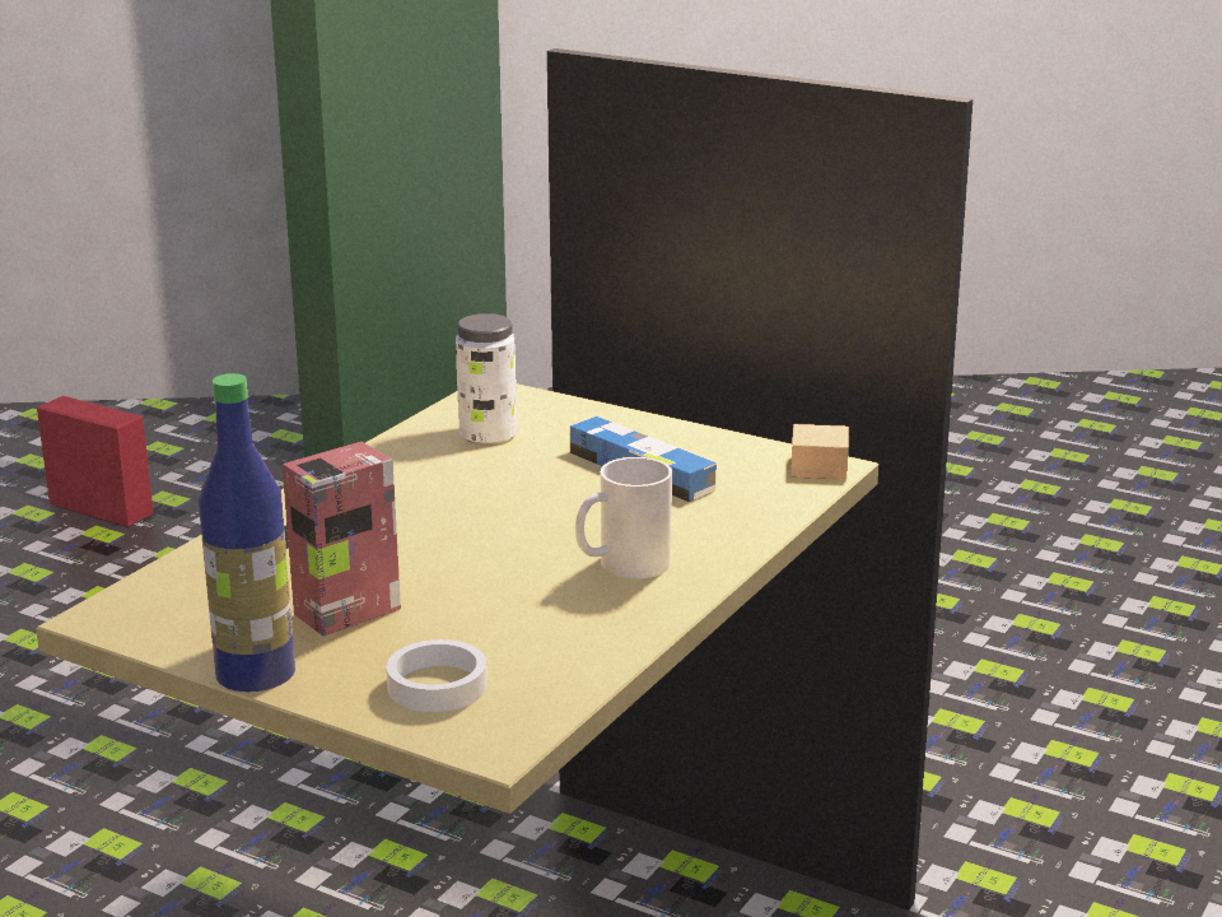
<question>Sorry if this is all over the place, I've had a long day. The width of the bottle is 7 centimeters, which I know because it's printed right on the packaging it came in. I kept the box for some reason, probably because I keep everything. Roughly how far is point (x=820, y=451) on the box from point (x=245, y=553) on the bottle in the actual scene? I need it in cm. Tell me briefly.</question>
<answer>70 centimeters</answer>
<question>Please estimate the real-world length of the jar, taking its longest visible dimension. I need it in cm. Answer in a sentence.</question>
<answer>It's 15 centimeters long.</answer>
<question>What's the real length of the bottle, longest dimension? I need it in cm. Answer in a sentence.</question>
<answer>It's 28 centimeters long.</answer>
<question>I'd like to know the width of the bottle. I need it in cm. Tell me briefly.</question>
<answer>7 centimeters</answer>
